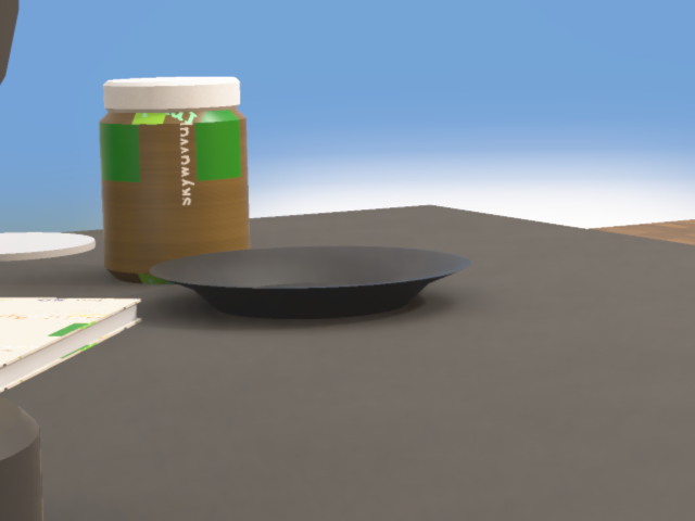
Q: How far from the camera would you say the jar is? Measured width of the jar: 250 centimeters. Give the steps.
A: 250 centimeters can't be right, so I'll go by the picture.
Actual size: about 7.2 cm
Edge pixels: (101, 183), (247, 177)
Apparent size = sqrt((247 - 101)^2 + (183 - 177)^2) = 146 px
Focal length: about 1890 px
Depth = focal length * actual size / apparent size = 1890 * 7.2 / 146 = 93.2 cm
